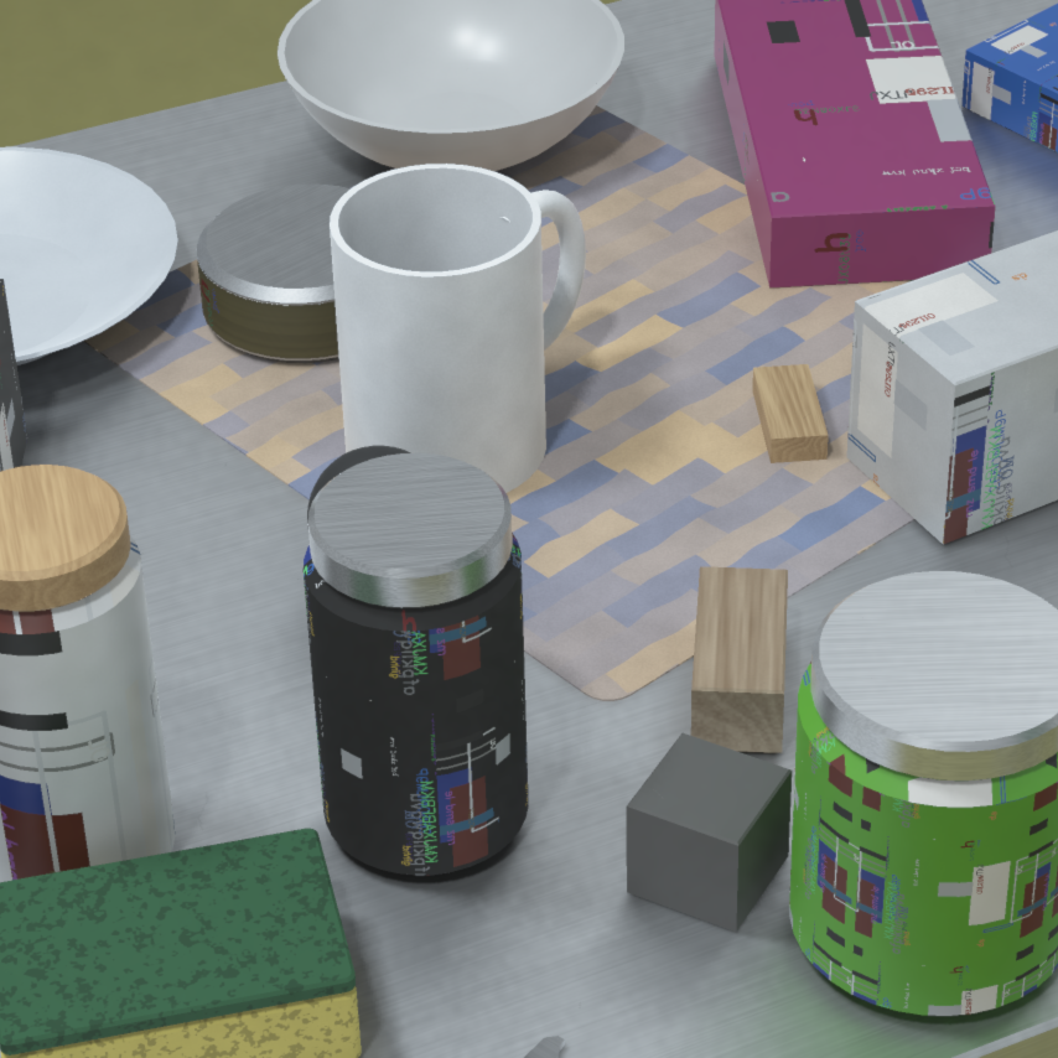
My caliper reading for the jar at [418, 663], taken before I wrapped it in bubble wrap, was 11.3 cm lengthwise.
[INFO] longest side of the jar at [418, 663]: 11.3 cm
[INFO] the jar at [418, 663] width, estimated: 5.4 cm
